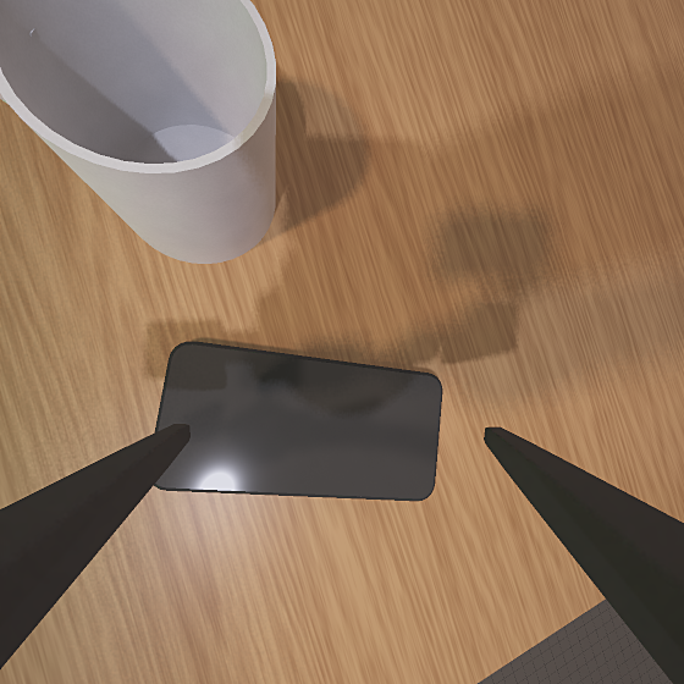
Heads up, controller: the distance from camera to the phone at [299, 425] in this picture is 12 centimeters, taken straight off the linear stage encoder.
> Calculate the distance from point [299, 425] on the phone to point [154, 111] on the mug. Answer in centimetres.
About 13 centimeters.
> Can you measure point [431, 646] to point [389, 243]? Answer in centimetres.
About 18 centimeters.
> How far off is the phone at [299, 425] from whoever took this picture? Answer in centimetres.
12 centimeters.
